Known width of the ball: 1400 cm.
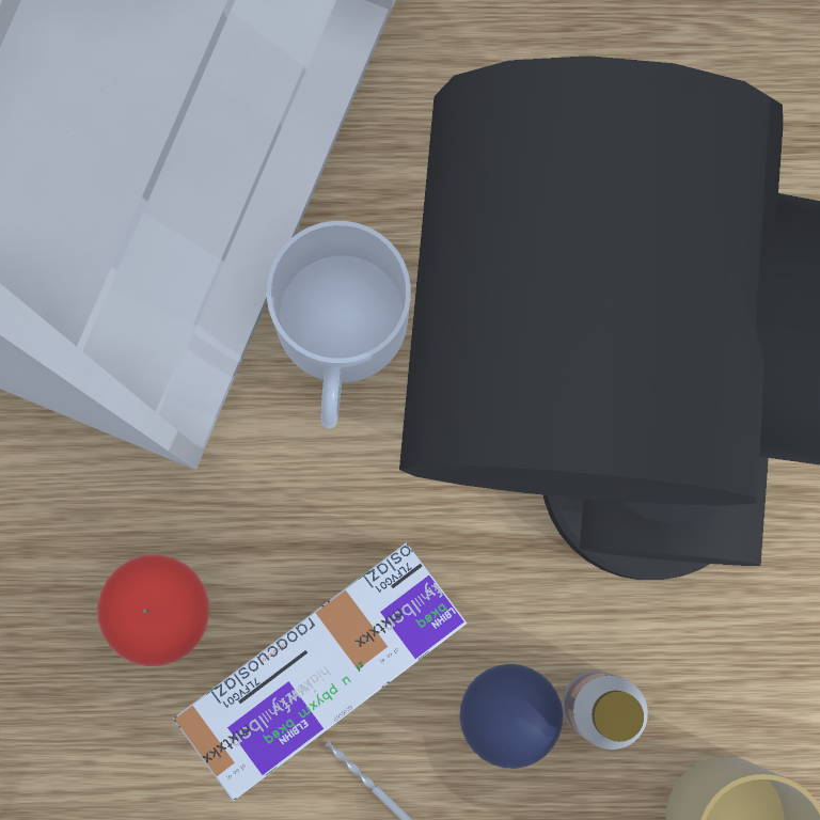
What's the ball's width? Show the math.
1400 cm can't be right, so I'll go by the picture.
Distance: about 110.2 cm
Opposite edges: (460, 716), (562, 716)
Size in the image = 562 - 460 = 102 px
Focal length: about 1730 px
Real size = distance * size in the image / focal length = 110.2 * 102 / 1730 = 6.5 cm
